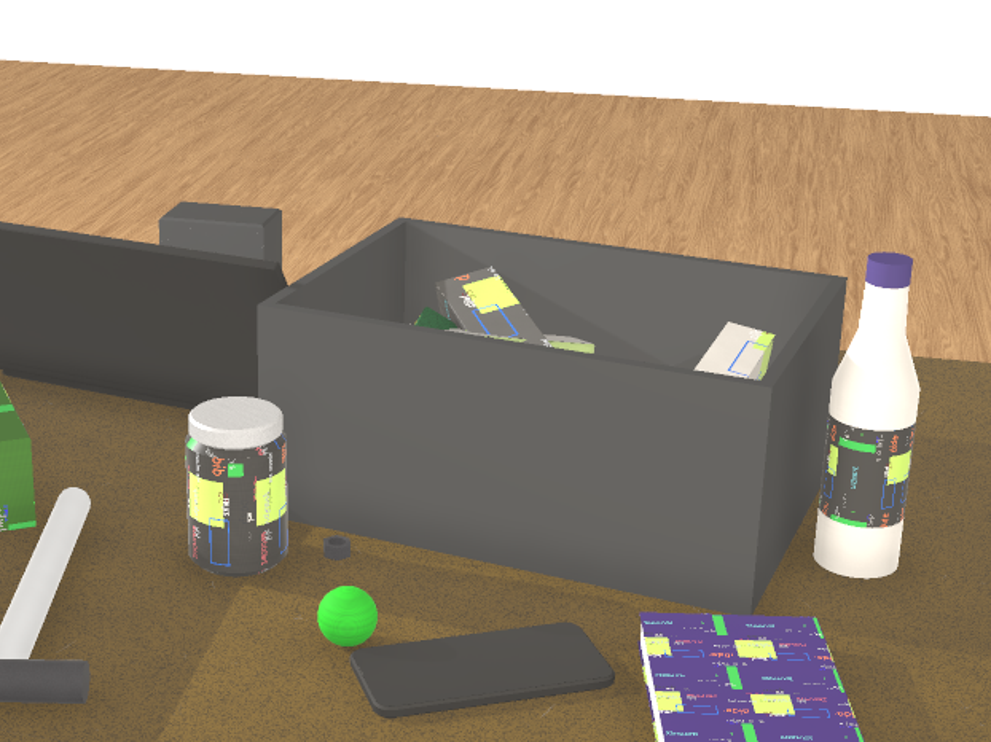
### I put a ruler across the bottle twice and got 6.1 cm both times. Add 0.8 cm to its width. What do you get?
6.9 cm

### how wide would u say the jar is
7.2 cm

